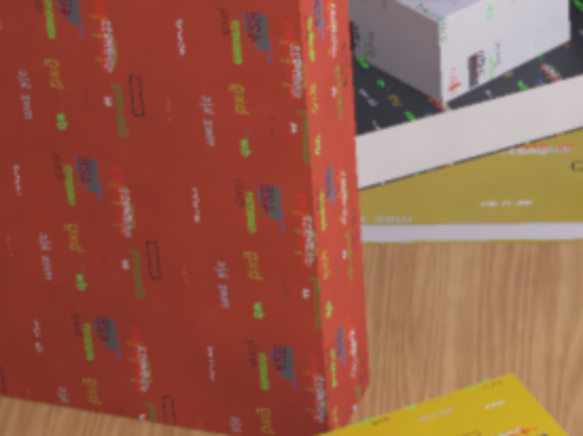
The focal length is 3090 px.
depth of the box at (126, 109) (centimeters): 134
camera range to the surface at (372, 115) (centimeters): 156
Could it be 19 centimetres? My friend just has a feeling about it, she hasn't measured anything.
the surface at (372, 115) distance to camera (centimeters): 156
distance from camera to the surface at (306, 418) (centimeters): 140
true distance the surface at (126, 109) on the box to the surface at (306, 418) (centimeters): 17
